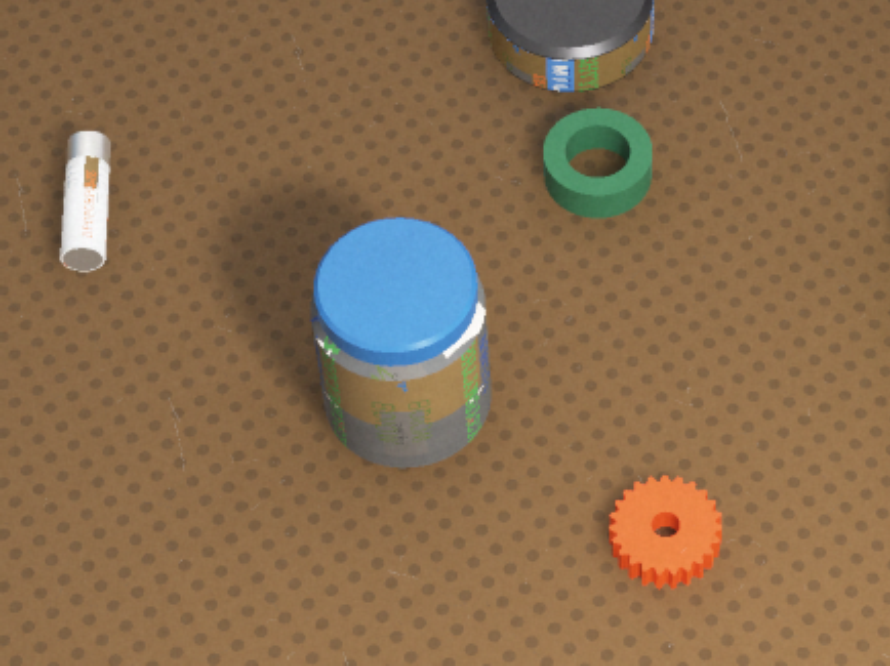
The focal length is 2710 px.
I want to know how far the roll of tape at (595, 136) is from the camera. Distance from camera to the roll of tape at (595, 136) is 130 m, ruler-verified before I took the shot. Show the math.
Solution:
130 m can't be right, so I'll go by the picture.
Actual size ≈ 5.2 cm
Opposite edges: (544, 163), (651, 163)
Size in the image = 651 − 544 = 107 px
Depth = focal length × actual size / size in the image = 2710 × 5.2 / 107 = 131.7 cm
